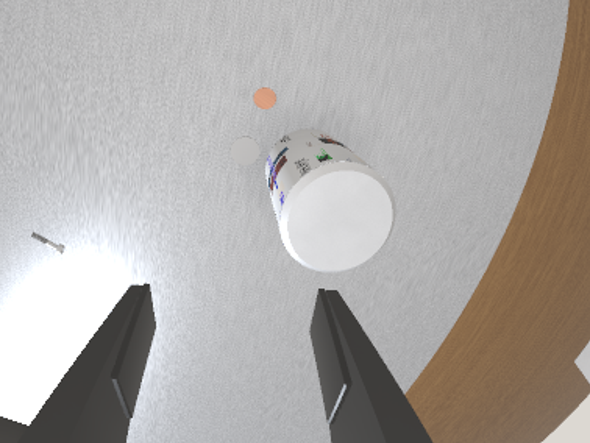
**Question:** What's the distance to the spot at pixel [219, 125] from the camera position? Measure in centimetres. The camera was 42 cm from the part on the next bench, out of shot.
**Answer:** Its depth is about 27.2 cm.

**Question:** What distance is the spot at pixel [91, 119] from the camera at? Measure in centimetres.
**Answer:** 24.7 cm or so.

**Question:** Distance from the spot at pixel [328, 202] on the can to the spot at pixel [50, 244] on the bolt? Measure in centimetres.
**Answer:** Around 27.7 cm.

